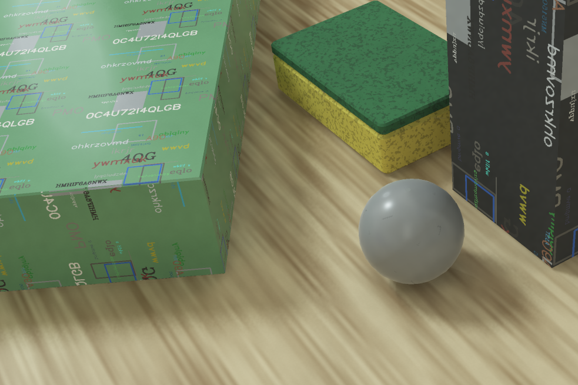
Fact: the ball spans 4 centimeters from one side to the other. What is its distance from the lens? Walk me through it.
Actual span = 4.0 cm, as given
Opposite edges: (374, 268), (448, 194)
Span in the image = √((448 - 374)² + (268 - 194)²) = 105 px
Focal length ≈ 950 px
Depth = focal length × actual span / span in the image = 950 × 4.0 / 105 = 36.2 cm
